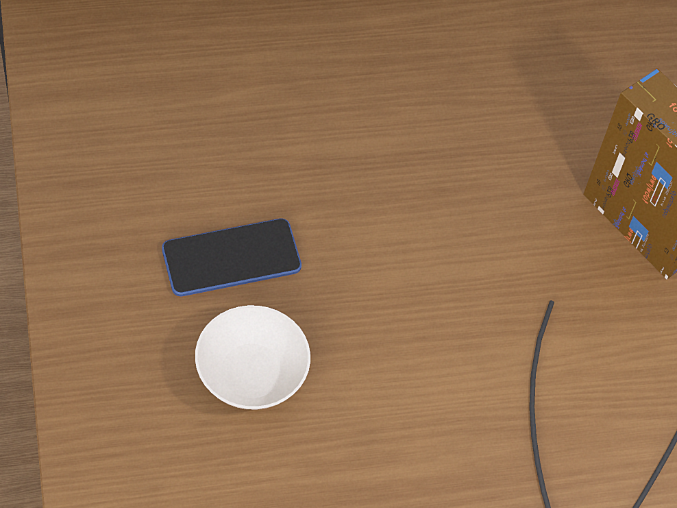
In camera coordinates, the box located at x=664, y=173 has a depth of 2.03 metres.
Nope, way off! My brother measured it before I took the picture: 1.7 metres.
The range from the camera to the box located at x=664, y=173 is 1.7 metres.
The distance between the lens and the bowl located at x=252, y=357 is 1.72 metres.
